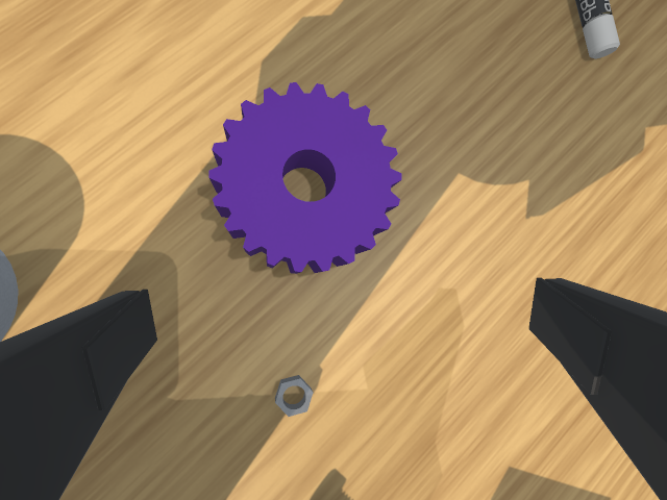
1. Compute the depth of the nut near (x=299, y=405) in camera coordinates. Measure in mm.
116
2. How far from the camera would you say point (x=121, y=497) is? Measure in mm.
109
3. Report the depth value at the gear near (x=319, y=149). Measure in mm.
109
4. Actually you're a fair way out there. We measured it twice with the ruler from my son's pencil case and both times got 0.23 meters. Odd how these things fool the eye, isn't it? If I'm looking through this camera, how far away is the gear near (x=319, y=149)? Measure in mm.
230
